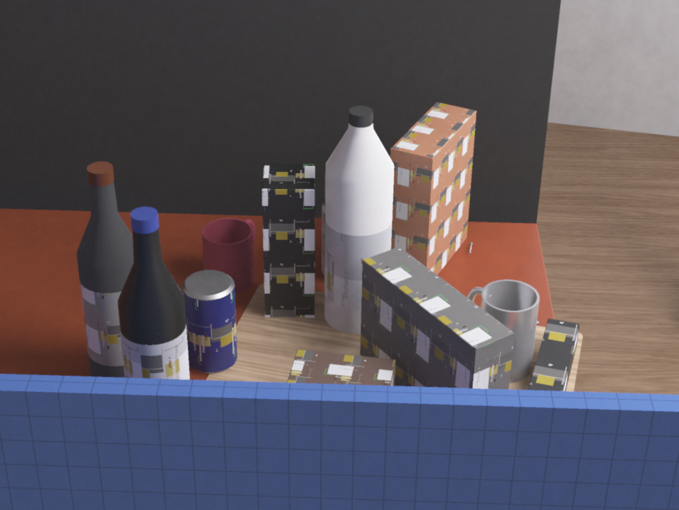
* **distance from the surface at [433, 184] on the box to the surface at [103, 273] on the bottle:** 47 cm.
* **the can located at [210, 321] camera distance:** 160 cm.
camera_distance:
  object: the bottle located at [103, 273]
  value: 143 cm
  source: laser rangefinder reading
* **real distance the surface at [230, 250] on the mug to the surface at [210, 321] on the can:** 18 cm.
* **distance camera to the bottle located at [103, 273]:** 143 cm.
